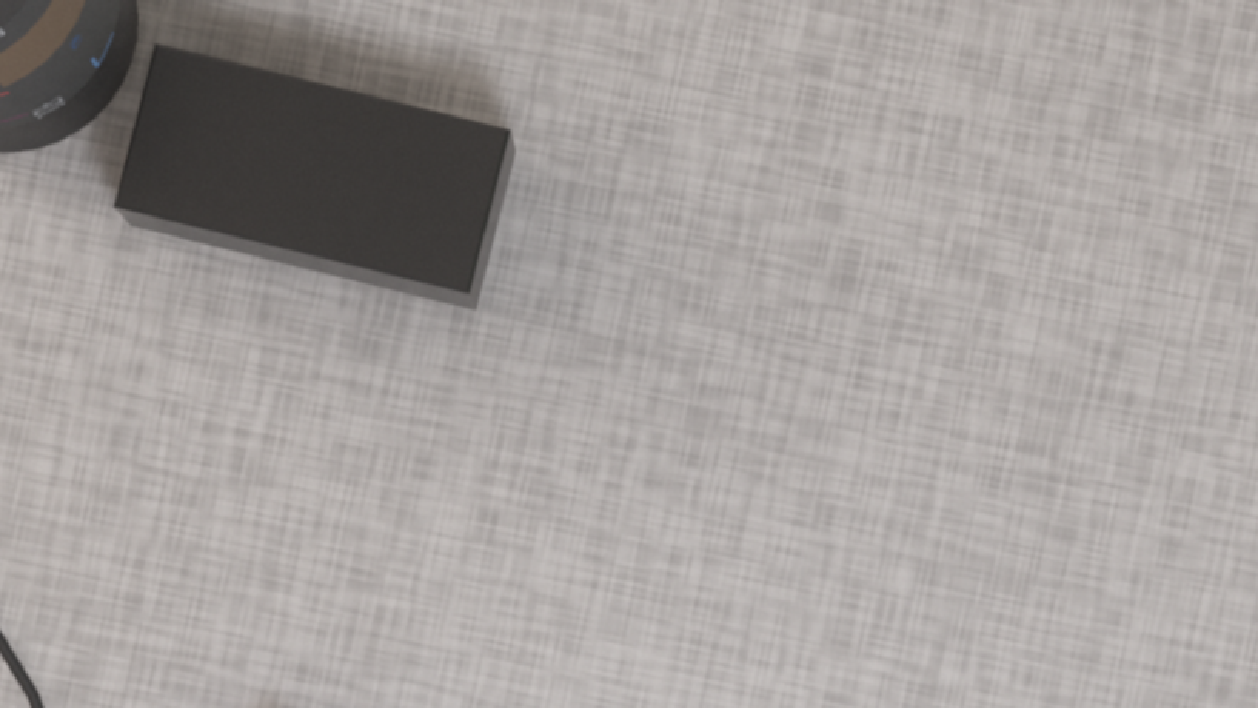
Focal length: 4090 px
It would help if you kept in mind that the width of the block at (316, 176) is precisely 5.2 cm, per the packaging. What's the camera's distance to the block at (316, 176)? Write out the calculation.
Actual size ≈ 5.2 cm (as stated)
Edge pixels: (293, 266), (337, 88)
Size in pixels = √((337 − 293)² + (266 − 88)²) = 183 px
Distance = focal length × actual size / size in pixels = 4090 × 5.2 / 183 = 116.2 cm
